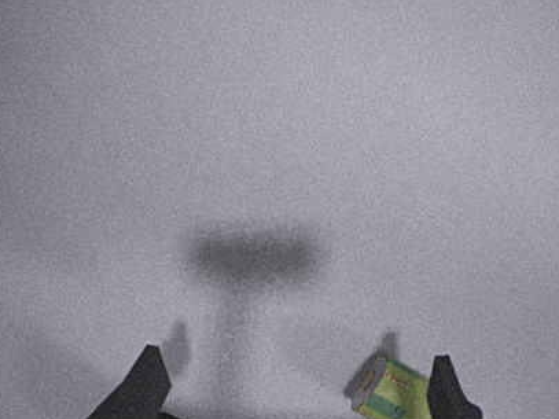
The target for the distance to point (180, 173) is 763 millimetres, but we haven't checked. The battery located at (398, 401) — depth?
approx. 143 millimetres

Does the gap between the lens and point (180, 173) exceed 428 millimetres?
no

